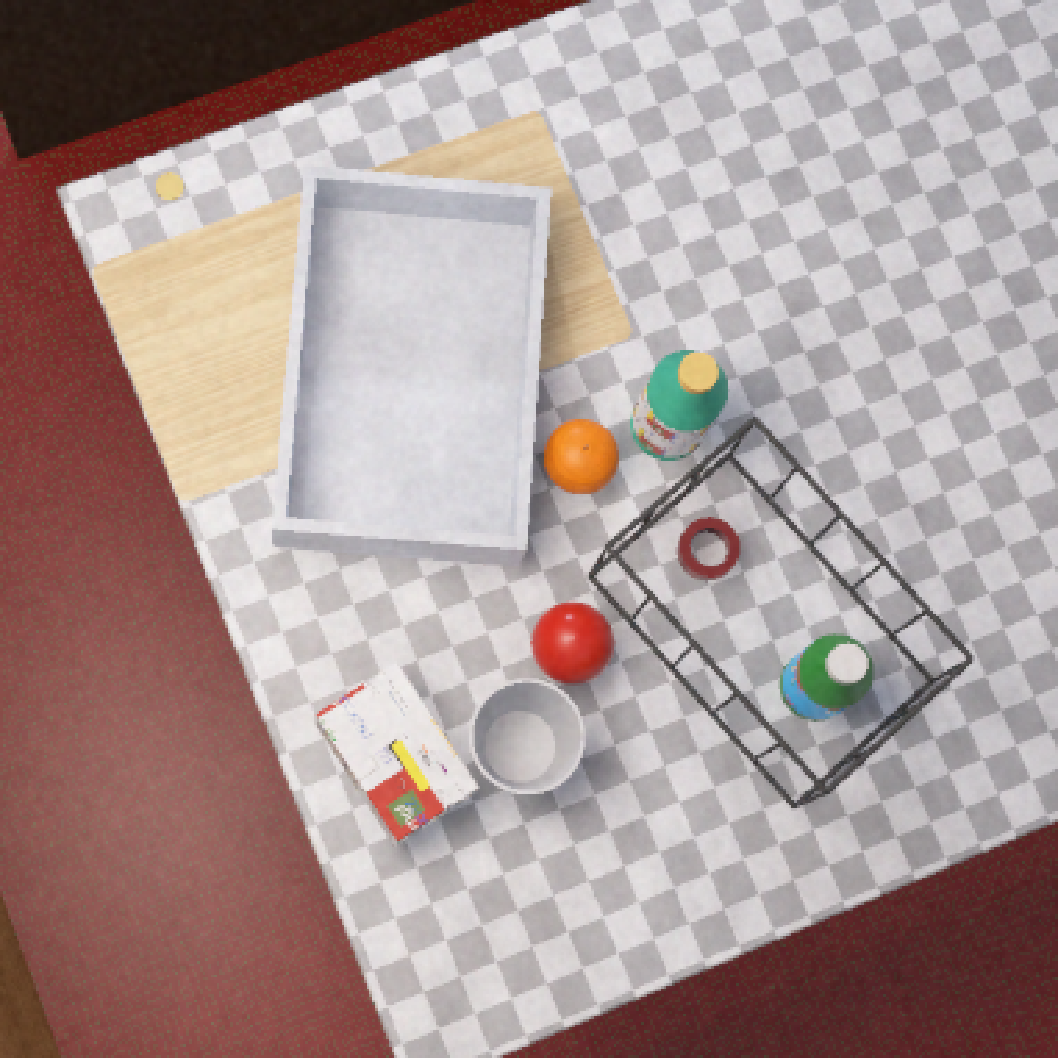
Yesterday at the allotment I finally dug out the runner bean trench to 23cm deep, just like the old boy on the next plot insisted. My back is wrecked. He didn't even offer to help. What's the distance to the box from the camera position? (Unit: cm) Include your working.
True size: about 11.8 cm
Edge pixels: (353, 689), (437, 817)
Apparent size = sqrt((437 - 353)^2 + (817 - 689)^2) = 153 px
Focal length: about 2500 px
Depth = focal length * true size / apparent size = 2500 * 11.8 / 153 = 192.8 cm
